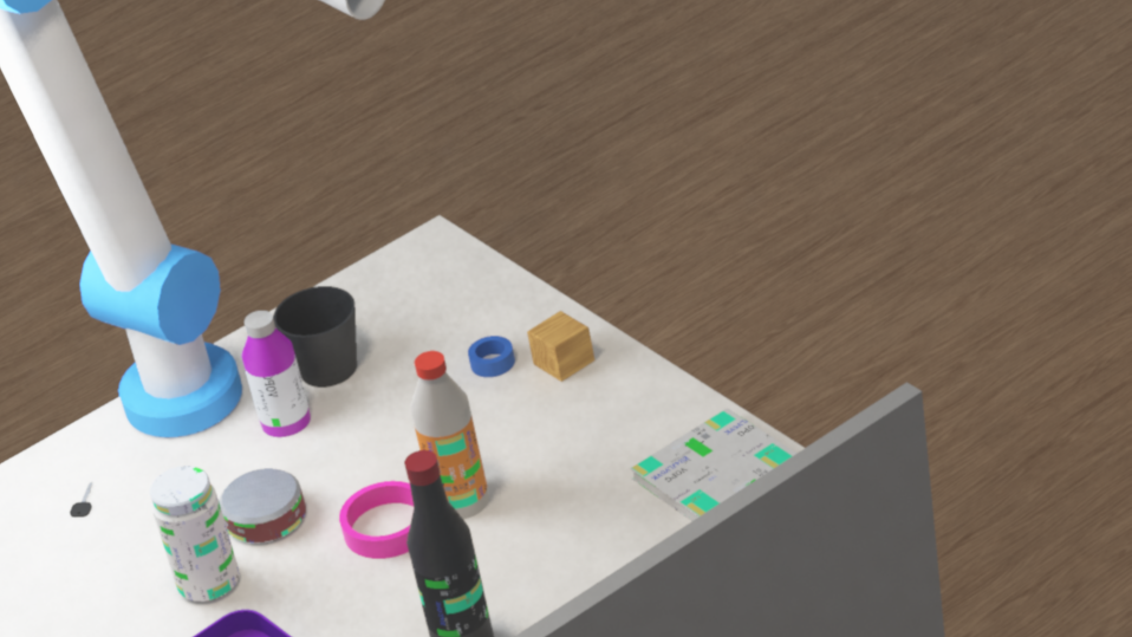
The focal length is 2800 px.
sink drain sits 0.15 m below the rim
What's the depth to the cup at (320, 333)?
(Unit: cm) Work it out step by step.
True size ≈ 7.1 cm
Endpoints: (295, 349), (355, 319)
Apparent size = √((355 − 295)² + (349 − 319)²) = 67 px
Depth = focal length × true size / apparent size = 2800 × 7.1 / 67 = 296.7 cm
